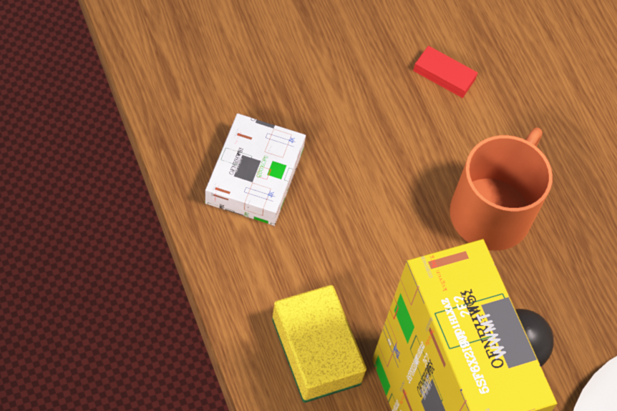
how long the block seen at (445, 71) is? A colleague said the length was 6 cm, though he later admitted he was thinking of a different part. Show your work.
Depth ≈ 127.6 cm
Edges: (419, 57), (470, 85)
Size in the image = √((470 - 419)² + (85 - 57)²) = 58 px
Focal length ≈ 1290 px
Physical size = depth · size in the image / focal length = 127.6 · 58 / 1290 = 5.7 cm
